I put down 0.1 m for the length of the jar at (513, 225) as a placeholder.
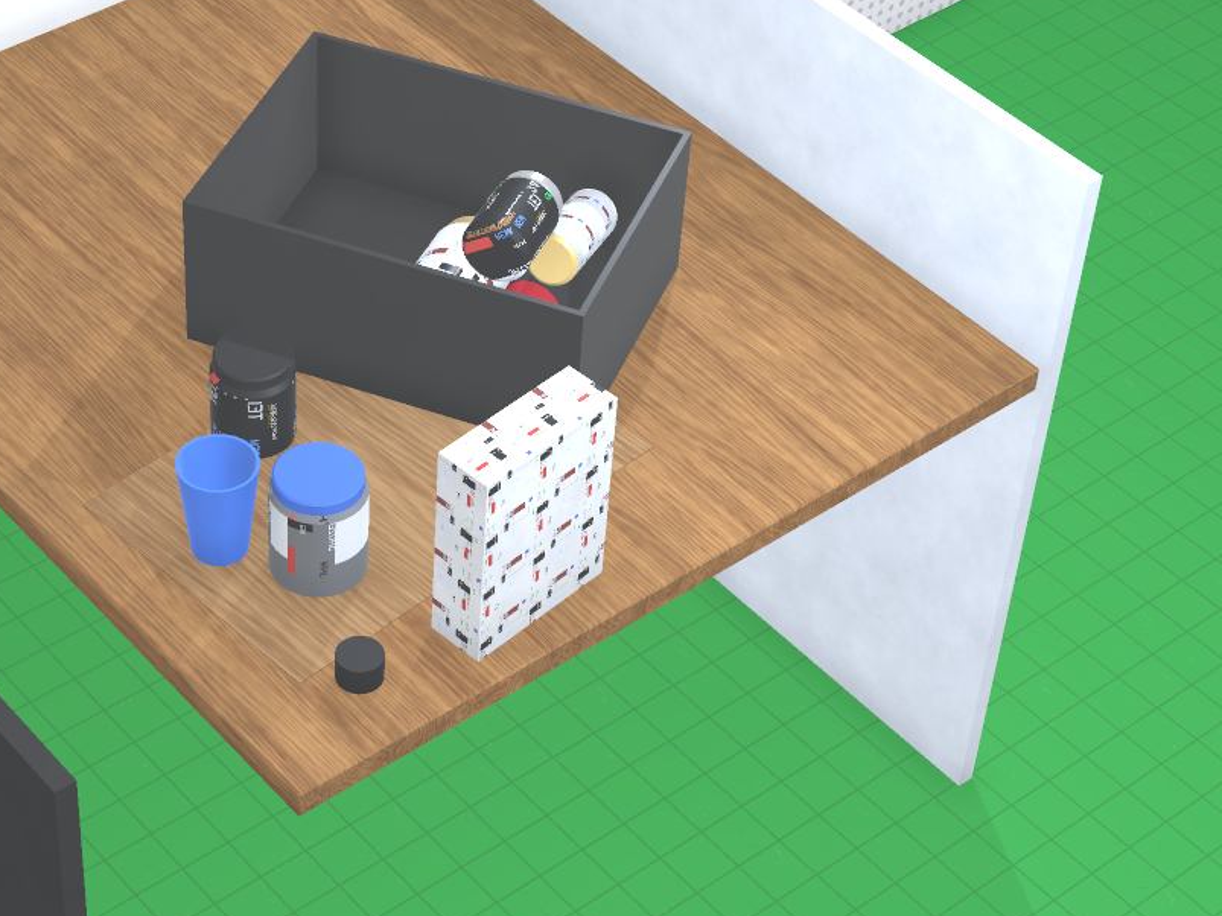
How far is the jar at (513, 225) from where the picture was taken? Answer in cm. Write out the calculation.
Actual size ≈ 11.5 cm
Edges: (480, 273), (546, 176)
Size in pixels = sqrt((546 - 480)^2 + (273 - 176)^2) = 117 px
Focal length ≈ 3080 px
Distance = focal length * actual size / size in pixels = 3080 * 11.5 / 117 = 302.7 cm
